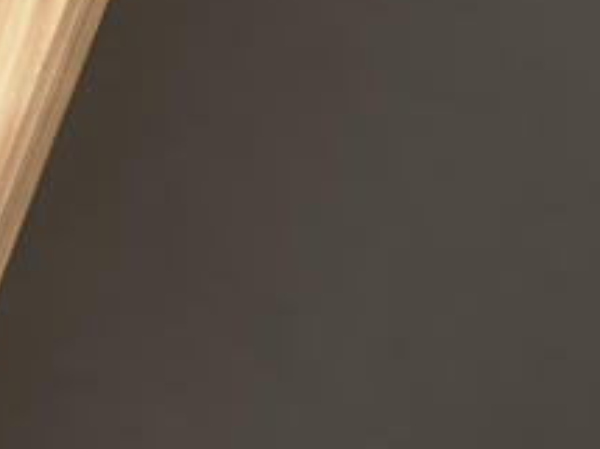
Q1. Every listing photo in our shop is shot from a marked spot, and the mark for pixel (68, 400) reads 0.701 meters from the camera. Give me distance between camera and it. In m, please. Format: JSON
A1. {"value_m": 0.701}

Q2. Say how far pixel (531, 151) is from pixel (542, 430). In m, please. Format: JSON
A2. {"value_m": 0.142}

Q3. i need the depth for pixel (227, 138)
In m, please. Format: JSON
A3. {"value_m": 0.682}

